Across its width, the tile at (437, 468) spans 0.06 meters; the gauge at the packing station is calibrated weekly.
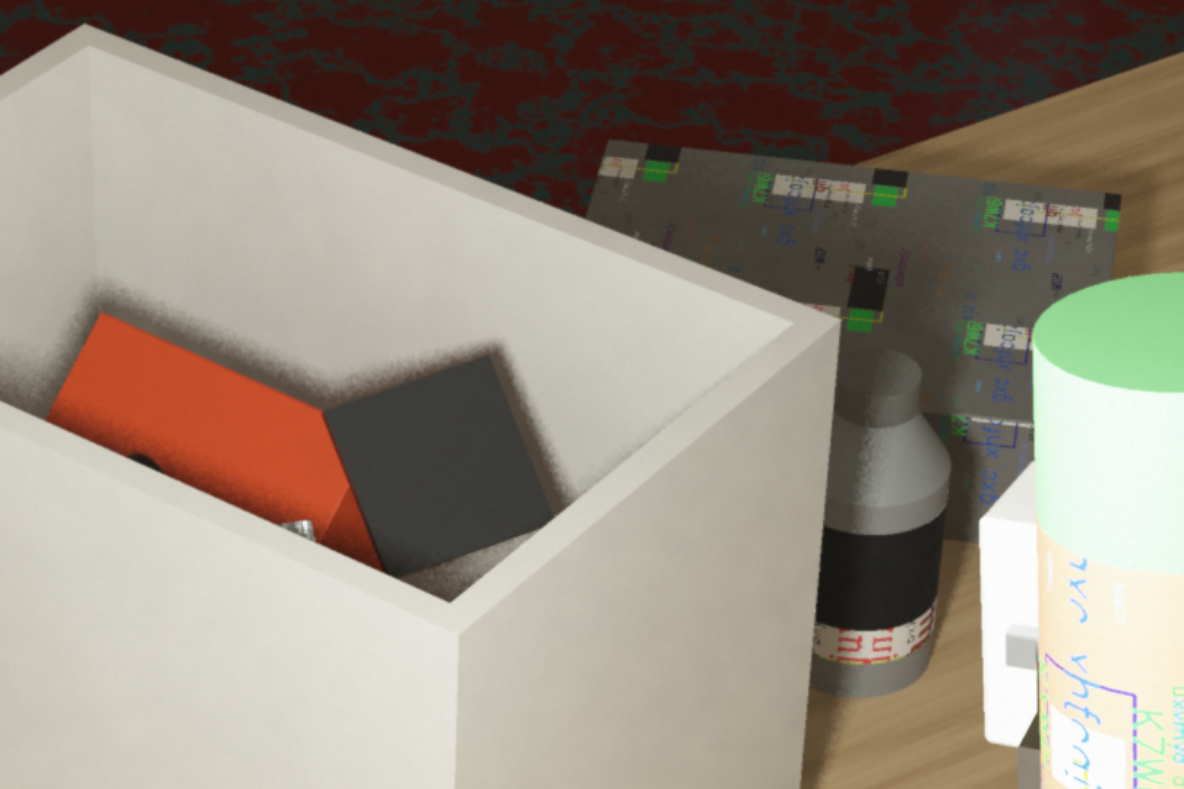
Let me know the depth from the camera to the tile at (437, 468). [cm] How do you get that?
Actual span ~ 6.0 cm (as stated)
Edge pixels: (356, 499), (519, 435)
Span in the image = sqrt((519 - 356)**2 + (499 - 435)**2) = 175 px
Focal length ~ 4420 px
Distance = focal length * actual span / span in the image = 4420 * 6.0 / 175 = 151.5 cm
